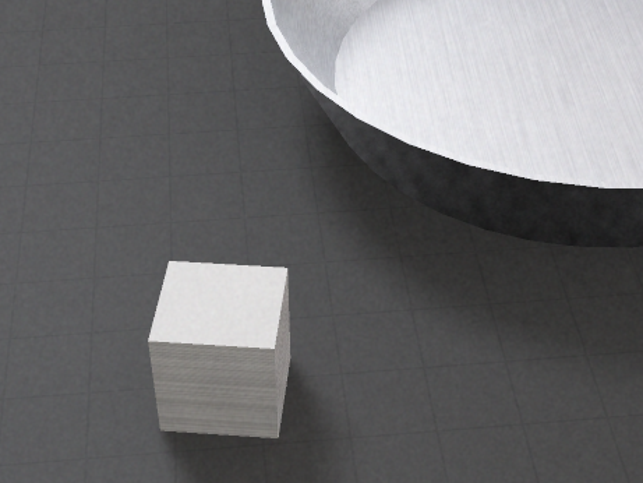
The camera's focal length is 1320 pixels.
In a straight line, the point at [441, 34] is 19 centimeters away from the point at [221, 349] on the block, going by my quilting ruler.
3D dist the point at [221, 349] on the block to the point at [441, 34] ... 19 centimeters
